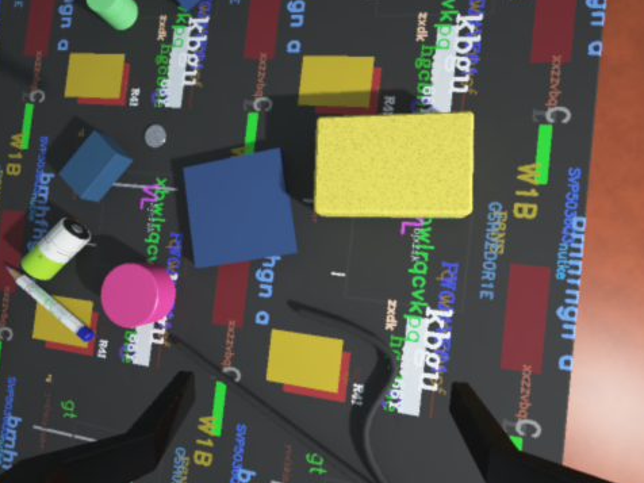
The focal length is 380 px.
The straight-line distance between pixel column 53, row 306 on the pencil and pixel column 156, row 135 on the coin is 17 cm.
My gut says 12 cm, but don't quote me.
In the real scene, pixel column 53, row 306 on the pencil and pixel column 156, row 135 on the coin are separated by 17 cm, point to point.
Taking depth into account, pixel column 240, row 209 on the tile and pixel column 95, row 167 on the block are 13 cm apart.
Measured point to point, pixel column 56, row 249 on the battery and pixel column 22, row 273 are 6 cm apart.
